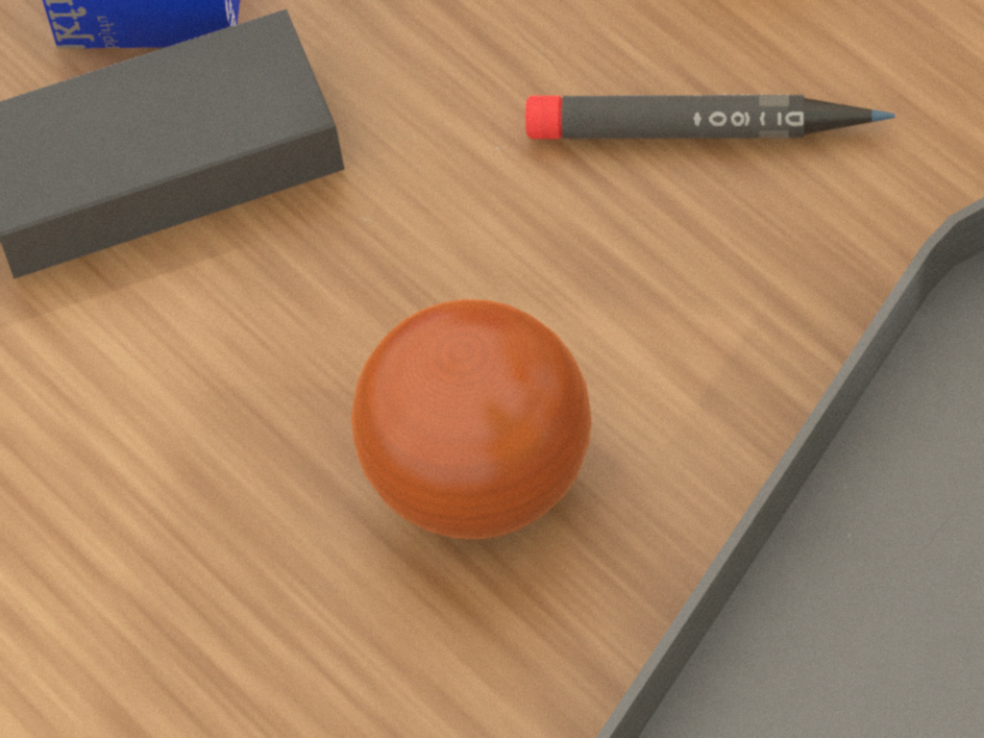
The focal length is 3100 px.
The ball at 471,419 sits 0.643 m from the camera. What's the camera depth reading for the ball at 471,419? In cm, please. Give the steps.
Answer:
Depth: about 64.3 cm (given)
There's nothing to calculate: the depth is 64.3 cm.
